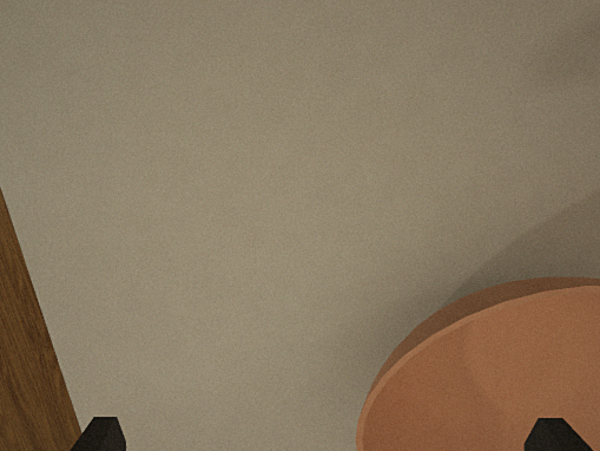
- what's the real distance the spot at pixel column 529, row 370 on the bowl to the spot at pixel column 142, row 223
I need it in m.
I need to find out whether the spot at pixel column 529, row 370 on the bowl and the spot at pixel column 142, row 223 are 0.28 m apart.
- 0.21 m
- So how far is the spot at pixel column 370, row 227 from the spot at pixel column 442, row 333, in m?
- 0.054 m
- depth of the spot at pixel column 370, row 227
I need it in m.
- 0.203 m
